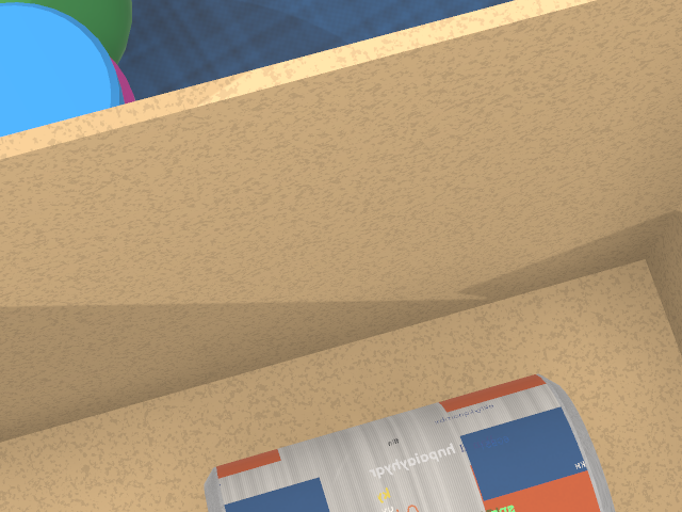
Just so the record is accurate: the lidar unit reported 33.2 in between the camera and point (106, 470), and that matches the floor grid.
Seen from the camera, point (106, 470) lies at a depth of 33.2 in.
